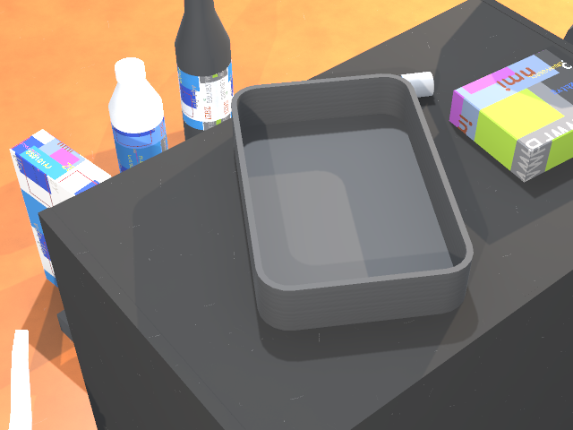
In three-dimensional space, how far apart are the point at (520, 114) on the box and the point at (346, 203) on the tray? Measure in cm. Approximately 14 centimeters.
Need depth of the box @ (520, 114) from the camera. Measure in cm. Approximately 66.7 centimeters.
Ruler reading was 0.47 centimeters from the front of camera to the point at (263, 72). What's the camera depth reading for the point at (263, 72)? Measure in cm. Roughly 121.8 centimeters. The 0.47 centimeters figure must have the wrong number or unit.
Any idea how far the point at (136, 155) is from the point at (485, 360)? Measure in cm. Approximately 52.4 centimeters.
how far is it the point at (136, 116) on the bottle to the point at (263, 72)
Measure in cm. Approximately 28.4 centimeters.
